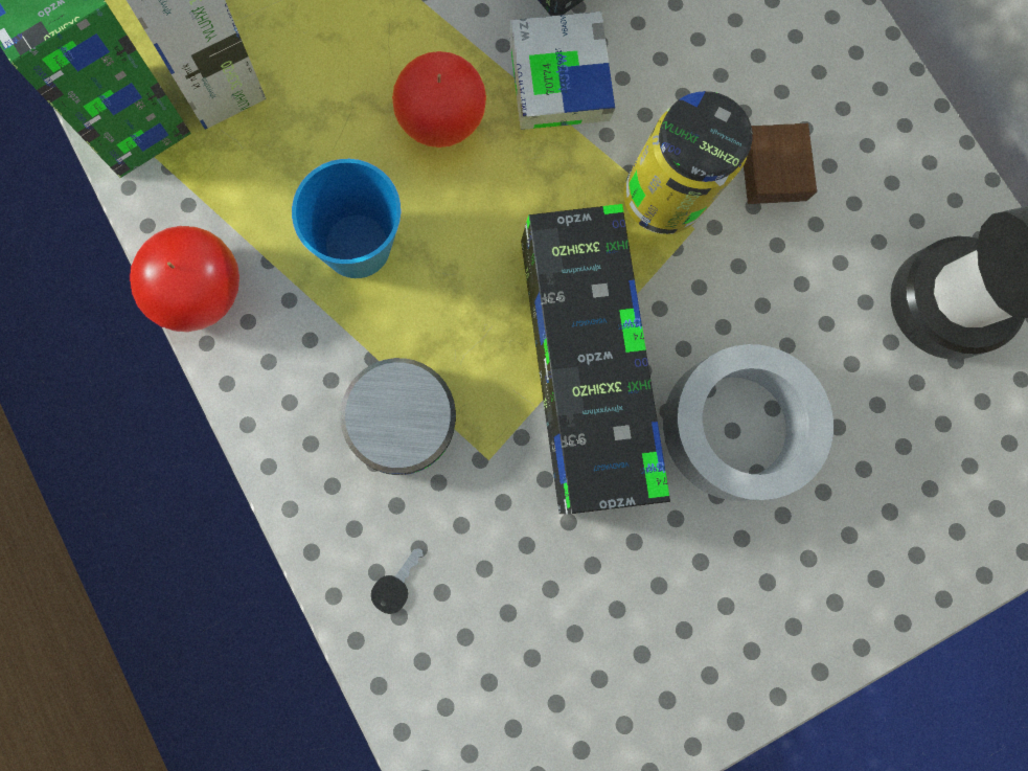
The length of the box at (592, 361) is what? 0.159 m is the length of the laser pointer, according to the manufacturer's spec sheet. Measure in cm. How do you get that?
Distance from the camera: about 70.2 cm
Endpoints: (573, 209), (614, 508)
Span in the image = sqrt((614 - 573)^2 + (508 - 209)^2) = 302 px
Focal length: about 1000 px
Physical span = distance from the camera * span in the image / focal length = 70.2 * 302 / 1000 = 21.2 cm
